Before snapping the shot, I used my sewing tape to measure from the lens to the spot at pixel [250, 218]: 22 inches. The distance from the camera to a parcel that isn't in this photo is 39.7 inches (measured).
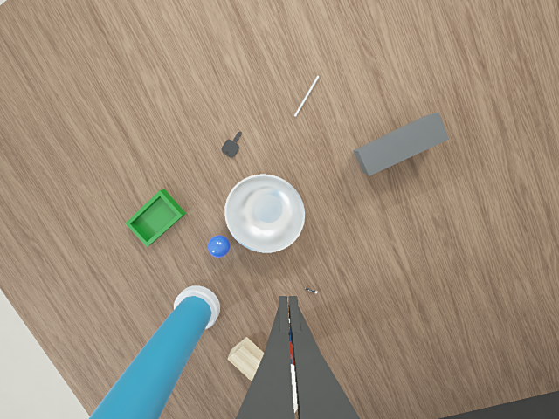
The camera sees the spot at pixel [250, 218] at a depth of 22 inches.
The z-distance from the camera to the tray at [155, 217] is 23.1 inches.
